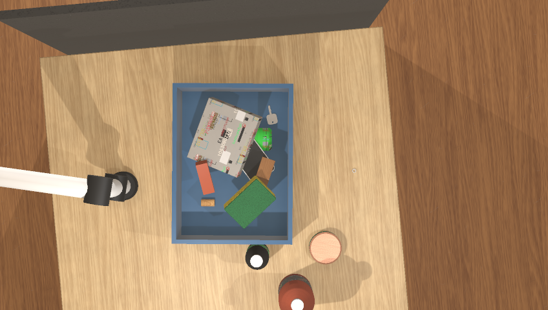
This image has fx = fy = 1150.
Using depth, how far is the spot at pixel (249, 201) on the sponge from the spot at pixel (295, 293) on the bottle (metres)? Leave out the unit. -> 0.27
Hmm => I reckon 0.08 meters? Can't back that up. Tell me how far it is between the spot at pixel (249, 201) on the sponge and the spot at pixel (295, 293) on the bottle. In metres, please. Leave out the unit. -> 0.27
